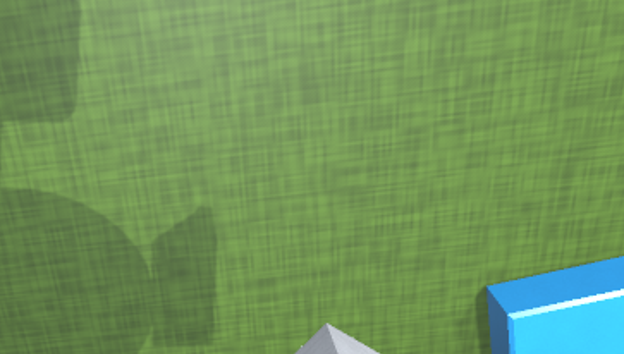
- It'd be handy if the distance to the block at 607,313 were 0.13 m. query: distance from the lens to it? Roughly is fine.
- 0.24 m
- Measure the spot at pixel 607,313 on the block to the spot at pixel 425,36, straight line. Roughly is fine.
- 0.11 m
